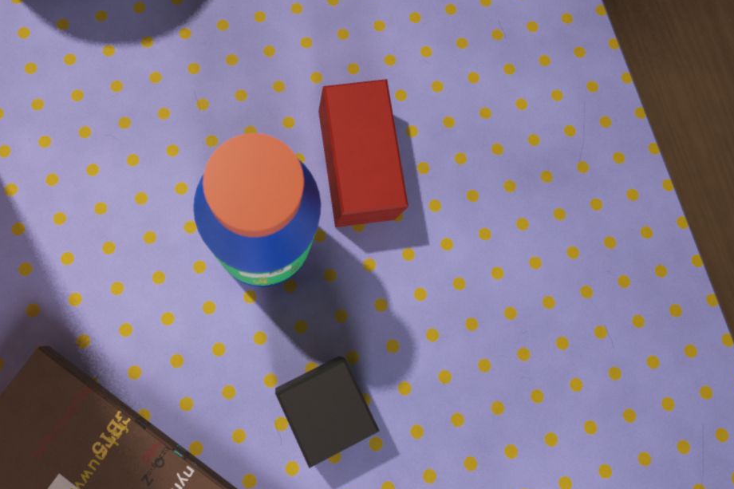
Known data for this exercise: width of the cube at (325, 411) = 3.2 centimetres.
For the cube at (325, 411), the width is 3.2 centimetres.
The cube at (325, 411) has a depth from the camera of 28.5 centimetres.
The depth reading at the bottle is 20.3 centimetres.
